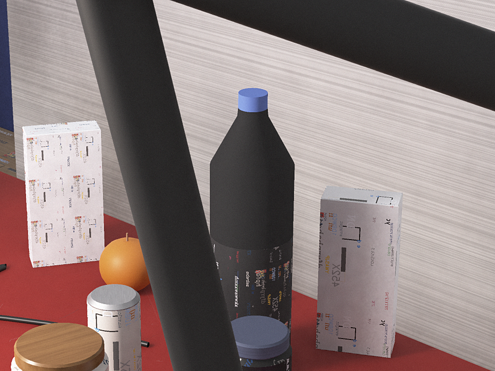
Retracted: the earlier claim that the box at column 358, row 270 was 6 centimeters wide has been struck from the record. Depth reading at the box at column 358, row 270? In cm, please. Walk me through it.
Physical span: about 8.7 cm
Opposite edges: (318, 269), (398, 274)
Apparent span = sqrt((398 - 318)^2 + (274 - 269)^2) = 80 px
Focal length: about 1380 px
Depth = focal length * physical span / apparent span = 1380 * 8.7 / 80 = 150.1 cm
